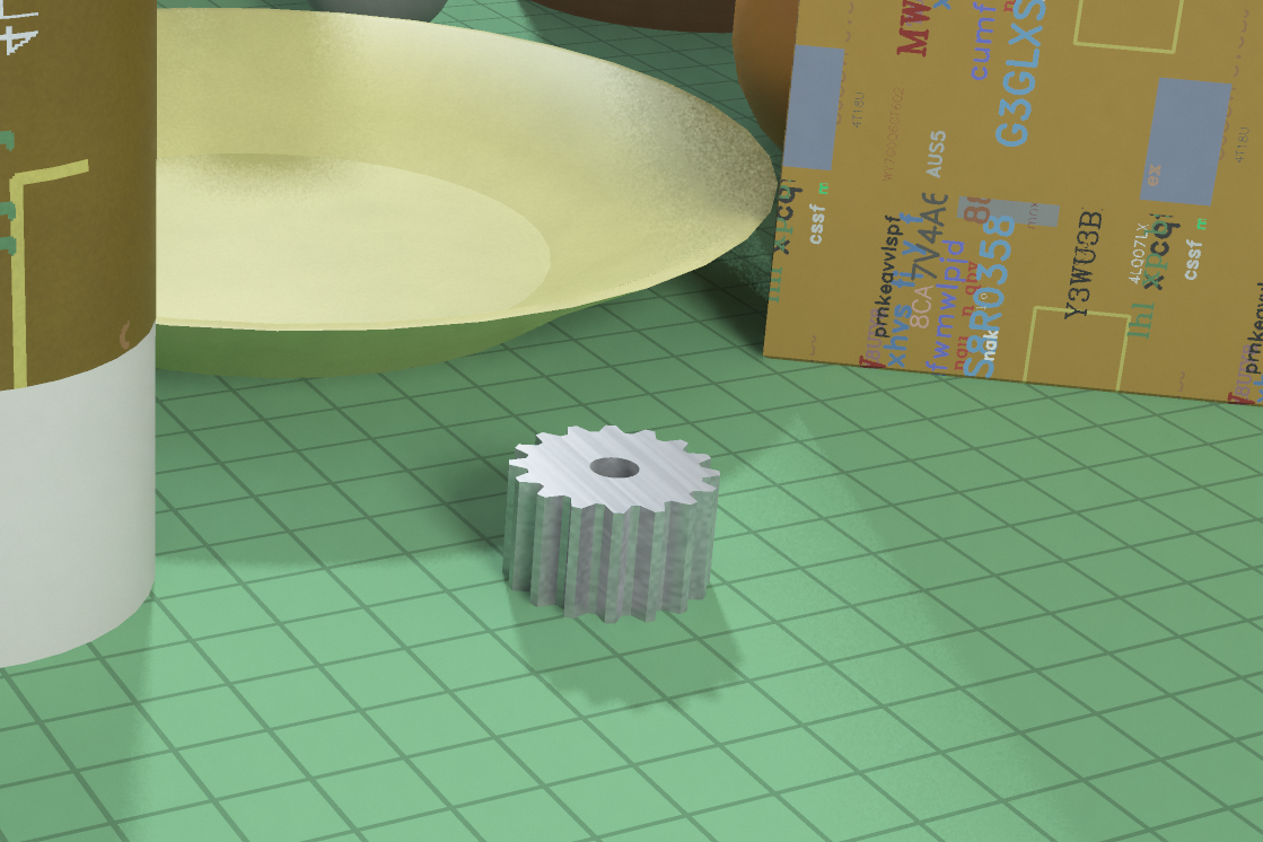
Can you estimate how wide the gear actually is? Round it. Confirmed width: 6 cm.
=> 6 cm
